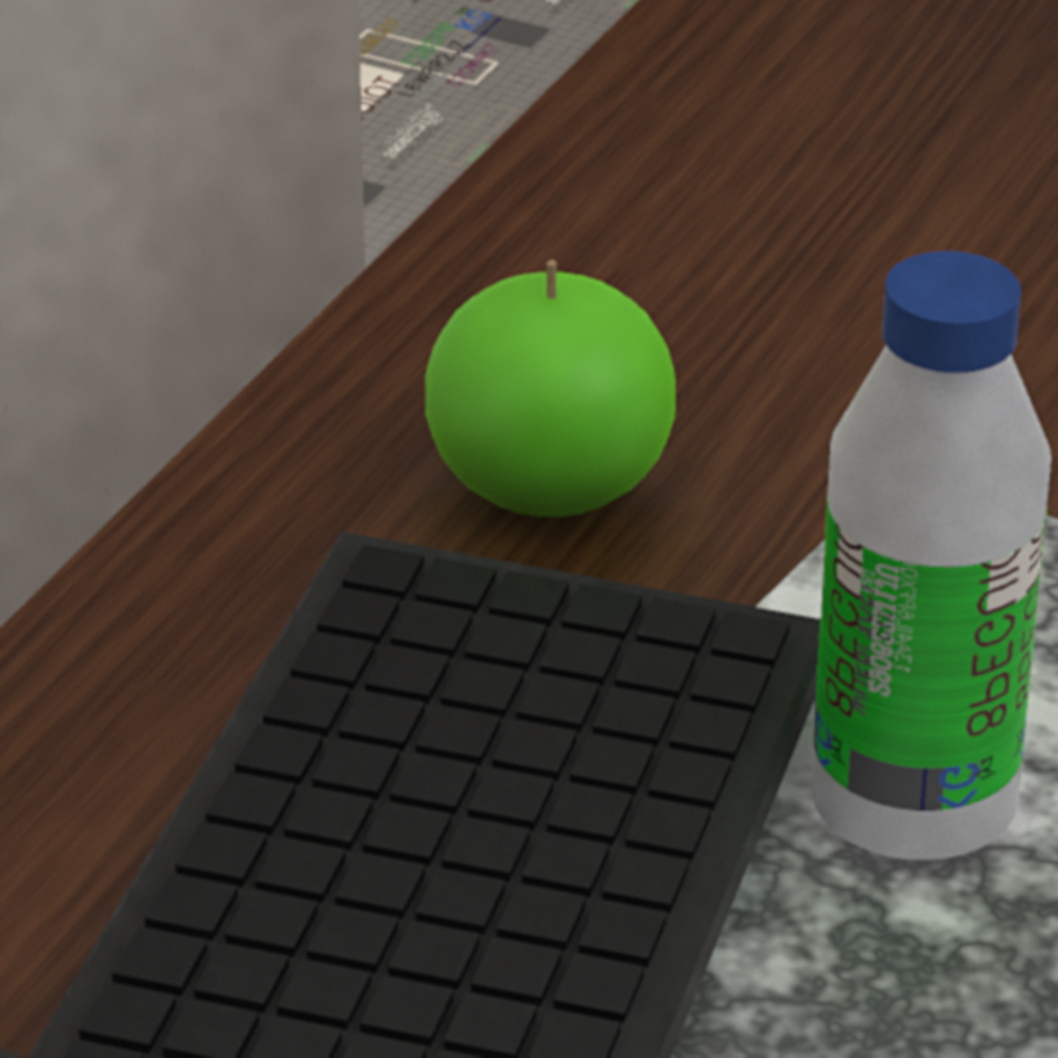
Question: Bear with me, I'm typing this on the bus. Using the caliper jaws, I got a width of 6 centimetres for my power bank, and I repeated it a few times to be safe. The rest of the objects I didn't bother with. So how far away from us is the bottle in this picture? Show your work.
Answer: Physical size ≈ 4.9 cm
Edge pixels: (826, 546), (1038, 564)
Apparent size = √((1038 - 826)² + (564 - 546)²) = 213 px
Focal length ≈ 4020 px
Distance from the camera = focal length × physical size / apparent size = 4020 × 4.9 / 213 = 92.5 cm
